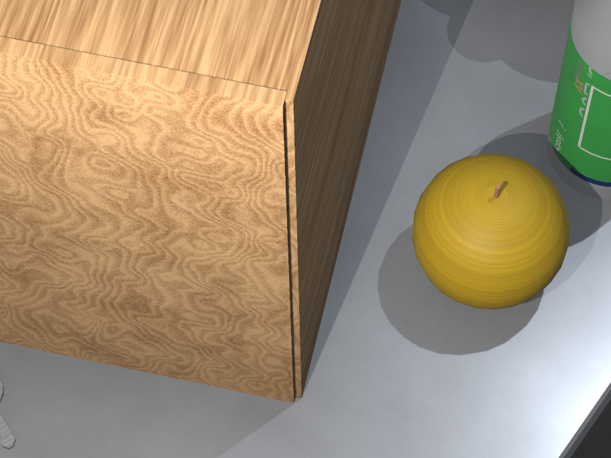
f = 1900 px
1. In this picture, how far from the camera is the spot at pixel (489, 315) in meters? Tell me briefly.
It's 1.038 metres away.
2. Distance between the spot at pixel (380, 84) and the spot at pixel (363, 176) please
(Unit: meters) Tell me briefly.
Roughly 0.062 metres.
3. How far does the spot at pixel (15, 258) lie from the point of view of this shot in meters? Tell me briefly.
That's 0.933 metres.
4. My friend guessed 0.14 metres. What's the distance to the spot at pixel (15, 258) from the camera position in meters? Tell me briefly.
The depth is 0.933 metres.
